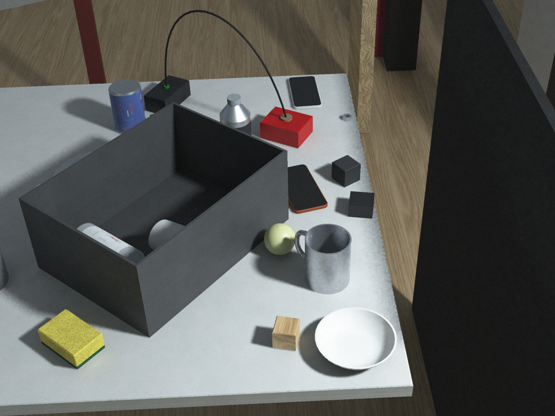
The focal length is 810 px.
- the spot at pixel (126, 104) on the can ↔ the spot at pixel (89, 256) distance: 0.56 m.
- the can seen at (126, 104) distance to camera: 1.85 m.
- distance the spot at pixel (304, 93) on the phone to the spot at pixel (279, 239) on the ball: 0.6 m.
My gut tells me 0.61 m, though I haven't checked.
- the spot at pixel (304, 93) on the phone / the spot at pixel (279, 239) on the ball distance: 0.6 m.
